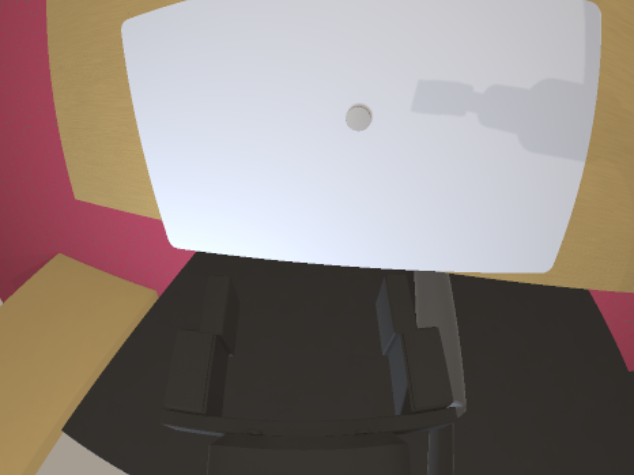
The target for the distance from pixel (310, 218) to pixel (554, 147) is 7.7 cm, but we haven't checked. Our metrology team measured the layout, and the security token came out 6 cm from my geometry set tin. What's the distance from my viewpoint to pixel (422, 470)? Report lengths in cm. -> Close to 44.6 cm.
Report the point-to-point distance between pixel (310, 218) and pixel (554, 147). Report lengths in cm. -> Somewhere around 26 cm.
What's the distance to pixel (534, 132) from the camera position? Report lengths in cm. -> Depth: 23.9 cm.
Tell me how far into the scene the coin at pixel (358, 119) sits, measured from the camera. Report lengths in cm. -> Maybe 26.9 cm.
